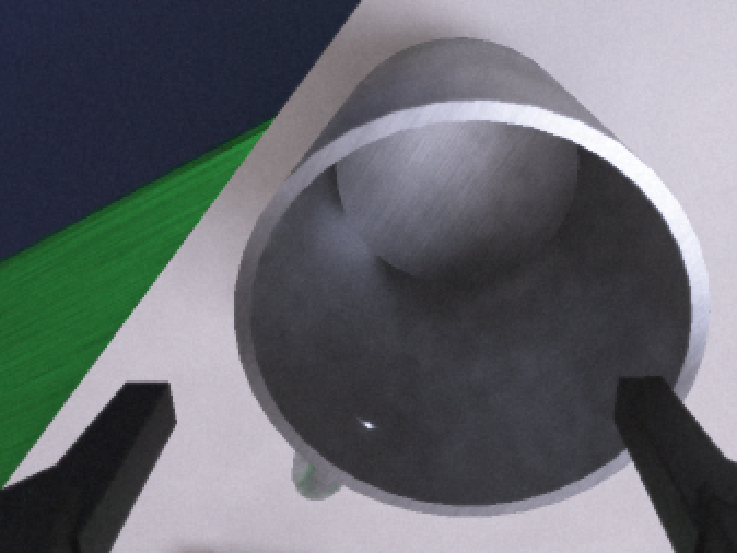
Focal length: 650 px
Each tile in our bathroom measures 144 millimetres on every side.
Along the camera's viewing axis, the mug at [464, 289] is 221 millimetres out.
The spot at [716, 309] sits 224 millimetres from the camera.
